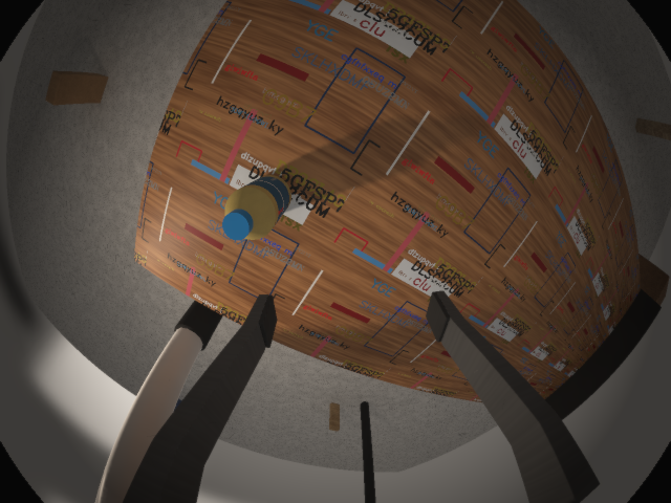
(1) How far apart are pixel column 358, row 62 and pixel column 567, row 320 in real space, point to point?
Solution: 87.9 cm
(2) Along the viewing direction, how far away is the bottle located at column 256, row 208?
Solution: 24 cm
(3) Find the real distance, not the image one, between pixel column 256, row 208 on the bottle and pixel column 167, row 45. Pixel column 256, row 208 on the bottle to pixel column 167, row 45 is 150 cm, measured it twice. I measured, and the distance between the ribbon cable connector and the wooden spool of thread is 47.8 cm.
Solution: 150 cm
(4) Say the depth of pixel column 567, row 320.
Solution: 48 cm
